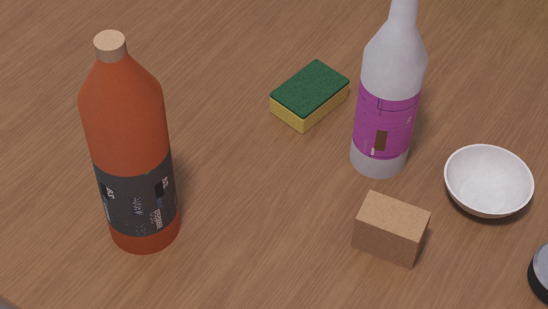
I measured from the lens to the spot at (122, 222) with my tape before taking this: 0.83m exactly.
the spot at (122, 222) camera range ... 0.83m
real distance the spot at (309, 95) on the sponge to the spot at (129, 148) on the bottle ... 0.315m
